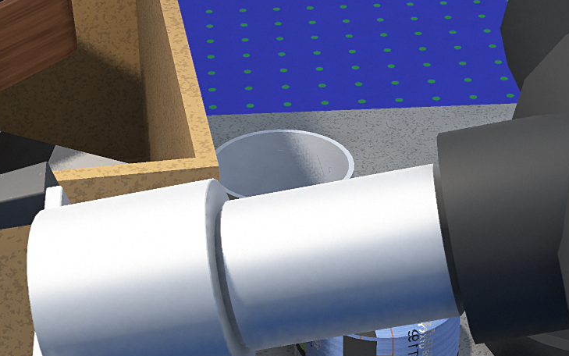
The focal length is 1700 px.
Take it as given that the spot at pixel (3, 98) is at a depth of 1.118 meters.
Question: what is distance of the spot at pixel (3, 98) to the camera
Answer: 1.118 meters.

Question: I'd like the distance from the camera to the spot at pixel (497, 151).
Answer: 0.515 meters.

